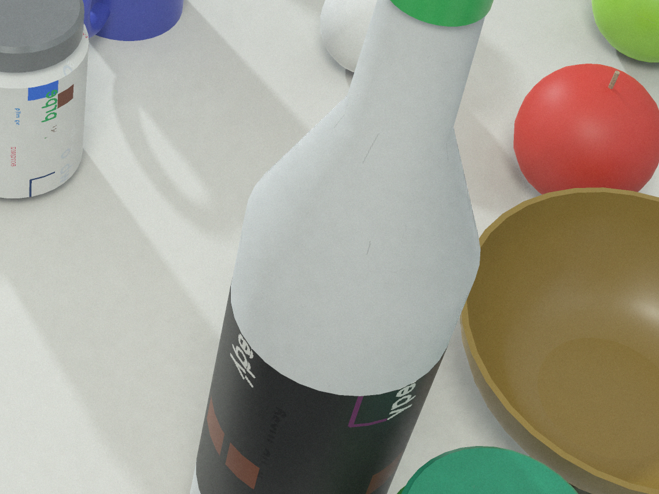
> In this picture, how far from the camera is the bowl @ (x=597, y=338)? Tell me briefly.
The camera sees the bowl @ (x=597, y=338) at a depth of 65.5 cm.
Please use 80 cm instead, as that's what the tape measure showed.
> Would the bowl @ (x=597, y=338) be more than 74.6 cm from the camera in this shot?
Yes.
